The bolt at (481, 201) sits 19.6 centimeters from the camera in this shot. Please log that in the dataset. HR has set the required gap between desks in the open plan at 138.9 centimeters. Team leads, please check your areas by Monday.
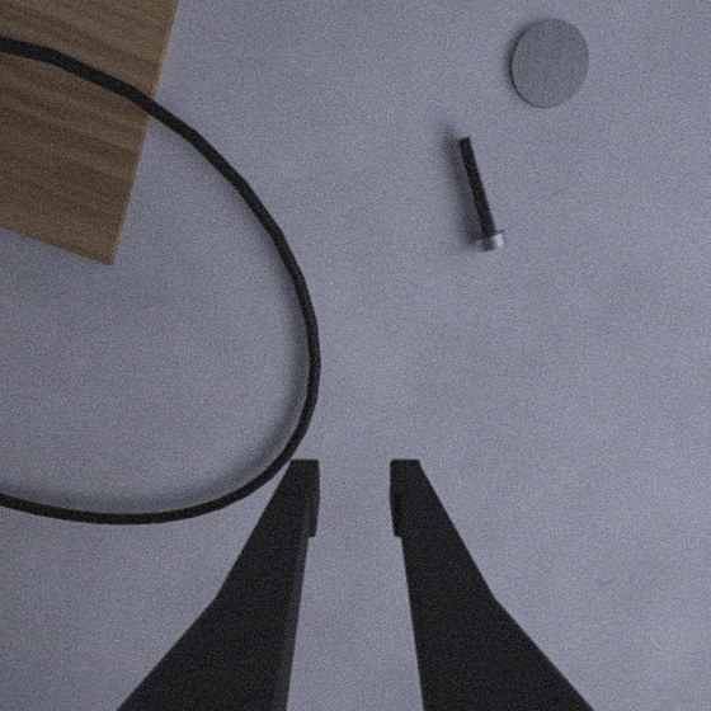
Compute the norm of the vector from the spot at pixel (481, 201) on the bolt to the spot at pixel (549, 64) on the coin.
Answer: 5.5 centimeters
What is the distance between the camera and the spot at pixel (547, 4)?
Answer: 18.6 centimeters
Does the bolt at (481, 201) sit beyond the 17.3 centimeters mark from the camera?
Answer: yep
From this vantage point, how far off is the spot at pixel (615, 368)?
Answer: 22.7 centimeters
